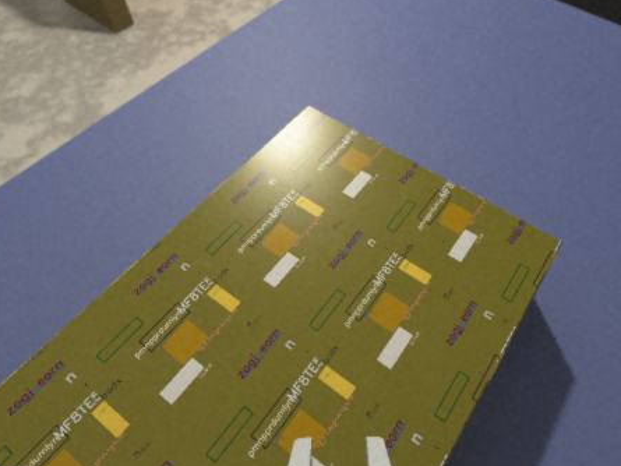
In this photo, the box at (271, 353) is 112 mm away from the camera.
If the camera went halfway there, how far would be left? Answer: 56 mm
